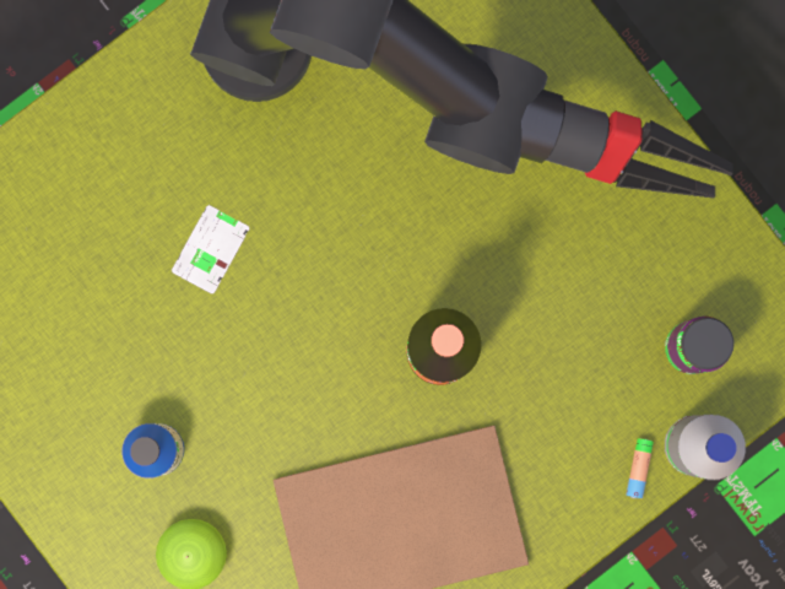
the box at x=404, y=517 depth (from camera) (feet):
6.9
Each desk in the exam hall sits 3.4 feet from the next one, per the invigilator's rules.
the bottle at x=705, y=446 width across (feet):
0.2
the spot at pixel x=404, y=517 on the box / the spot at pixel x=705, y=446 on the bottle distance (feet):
1.2
